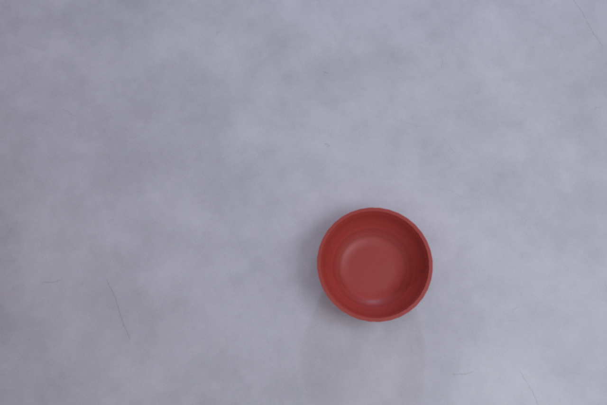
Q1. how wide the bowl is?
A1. About 3.7 inches.

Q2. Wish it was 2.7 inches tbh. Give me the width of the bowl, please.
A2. About 3.7 inches.

